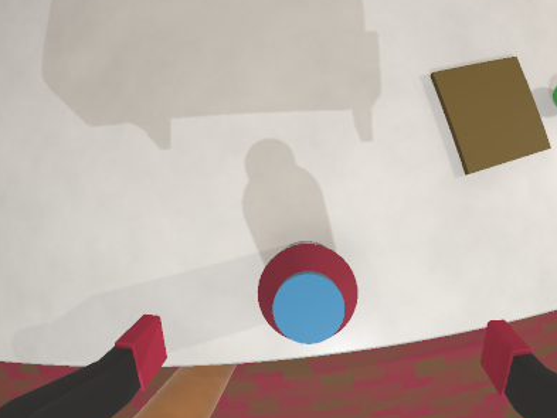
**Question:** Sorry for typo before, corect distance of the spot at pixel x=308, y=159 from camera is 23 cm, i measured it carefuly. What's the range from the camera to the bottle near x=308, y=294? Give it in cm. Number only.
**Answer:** 12.2

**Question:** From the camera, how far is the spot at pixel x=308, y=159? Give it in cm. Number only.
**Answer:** 23

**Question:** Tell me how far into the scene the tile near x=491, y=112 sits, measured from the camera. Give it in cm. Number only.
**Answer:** 21.9

